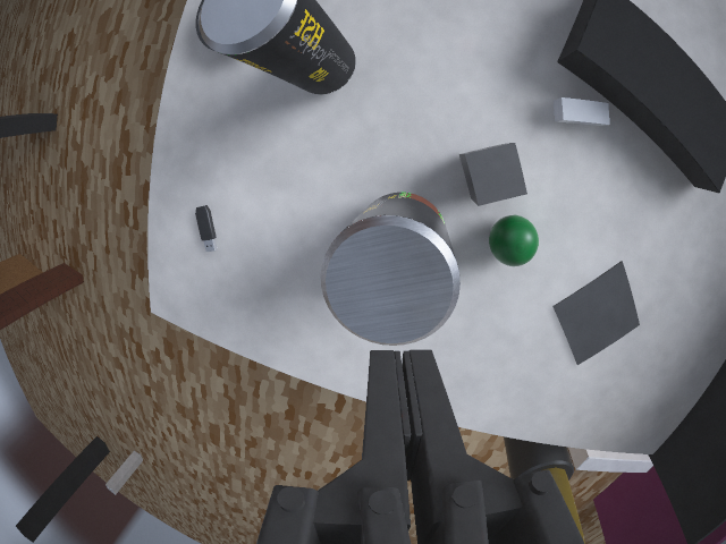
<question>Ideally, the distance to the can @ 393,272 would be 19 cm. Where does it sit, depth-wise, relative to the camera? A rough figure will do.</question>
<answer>Relative to the camera, the can @ 393,272 sits at a depth of 16 cm.</answer>
